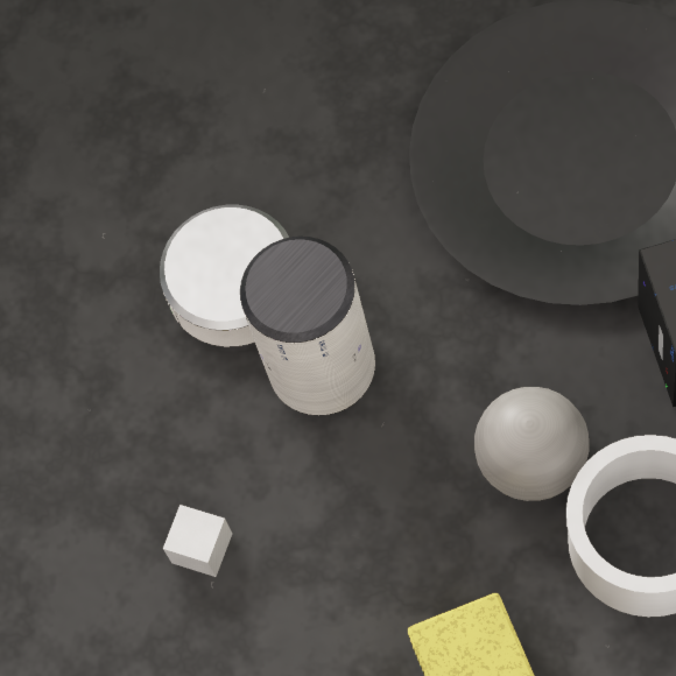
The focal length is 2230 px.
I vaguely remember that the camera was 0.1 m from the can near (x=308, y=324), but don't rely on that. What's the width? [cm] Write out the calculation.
Depth ~ 126.8 cm
Edges: (254, 340), (363, 311)
Size in pixels = sqrt((363 - 254)**2 + (340 - 311)**2) = 113 px
Actual size = depth * size in pixels / focal length = 126.8 * 113 / 2230 = 6.4 cm
